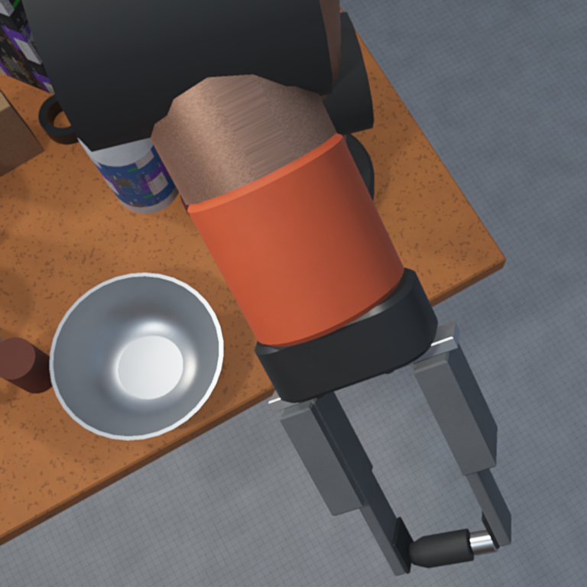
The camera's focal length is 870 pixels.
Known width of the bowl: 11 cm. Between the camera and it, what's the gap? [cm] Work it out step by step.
Actual size = 11.0 cm (your figure)
Edges: (54, 389), (217, 323)
Apparent size = sqrt((217 - 54)**2 + (389 - 323)**2) = 176 px
Depth = focal length * actual size / apparent size = 870 * 11.0 / 176 = 54.4 cm
